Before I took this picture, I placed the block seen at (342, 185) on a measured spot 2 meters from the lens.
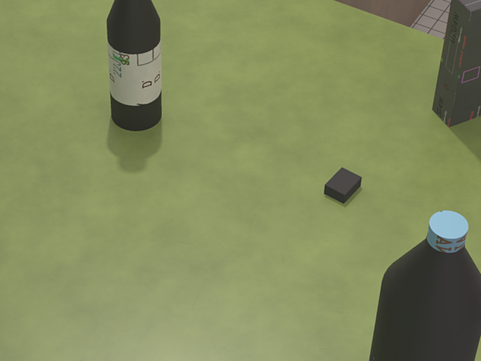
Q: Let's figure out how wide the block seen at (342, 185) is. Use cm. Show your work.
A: Depth: about 200.0 cm, as given
Opposite edges: (331, 197), (354, 173)
Apparent span = sqrt((354 - 331)^2 + (197 - 173)^2) = 33 px
Focal length: about 1320 px
Physical span = depth * apparent span / focal length = 200.0 * 33 / 1320 = 5.0 cm
